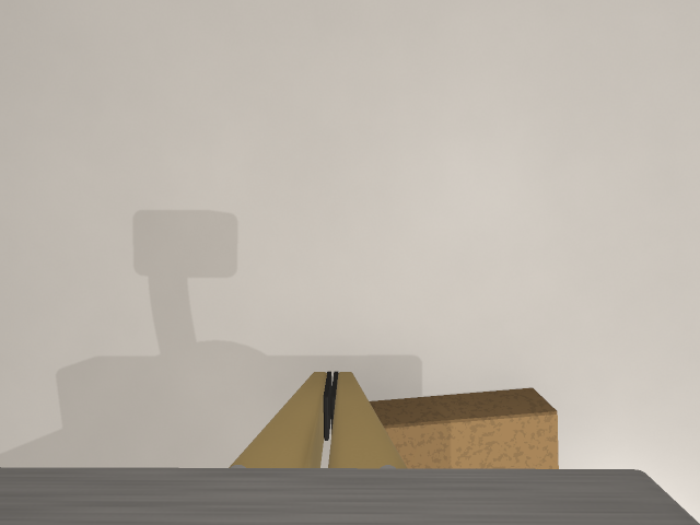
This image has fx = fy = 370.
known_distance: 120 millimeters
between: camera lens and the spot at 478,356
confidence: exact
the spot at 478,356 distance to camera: 120 millimeters.
